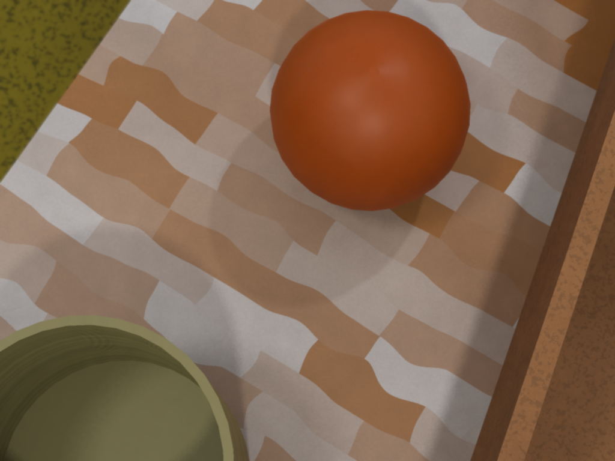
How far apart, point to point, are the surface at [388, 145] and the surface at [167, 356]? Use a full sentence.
The vector from the surface at [388, 145] to the surface at [167, 356] has a length of 0.099 meters.

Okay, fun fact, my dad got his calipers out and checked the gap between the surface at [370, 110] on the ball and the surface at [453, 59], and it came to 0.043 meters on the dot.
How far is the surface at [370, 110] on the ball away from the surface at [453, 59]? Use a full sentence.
Measured in 3D, the distance from the surface at [370, 110] on the ball to the surface at [453, 59] is 0.043 meters.

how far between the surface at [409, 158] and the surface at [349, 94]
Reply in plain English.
Straight-line distance, the surface at [409, 158] to the surface at [349, 94]: 0.031 meters.

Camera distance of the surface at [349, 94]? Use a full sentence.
Seen from the camera, the surface at [349, 94] lies at a depth of 0.384 meters.

